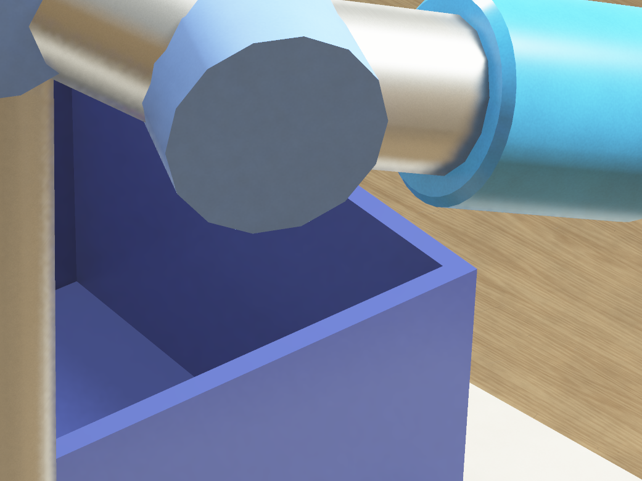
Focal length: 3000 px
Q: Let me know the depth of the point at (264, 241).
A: It's about 1384 millimeters away.
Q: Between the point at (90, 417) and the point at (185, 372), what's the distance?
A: Around 58 millimeters, point to point.
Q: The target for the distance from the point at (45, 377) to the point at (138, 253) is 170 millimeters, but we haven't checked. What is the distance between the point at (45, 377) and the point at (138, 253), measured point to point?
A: I get 541 millimeters.
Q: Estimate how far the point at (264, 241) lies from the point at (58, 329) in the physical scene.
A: About 172 millimeters.
